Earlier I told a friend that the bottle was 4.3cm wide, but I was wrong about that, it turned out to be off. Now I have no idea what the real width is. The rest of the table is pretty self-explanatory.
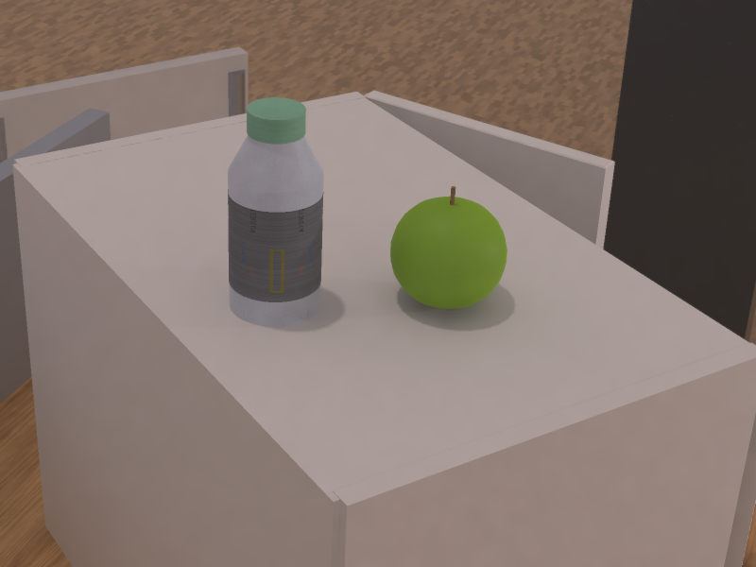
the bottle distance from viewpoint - 73cm.
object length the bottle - 12.1cm.
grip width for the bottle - 4.9cm.
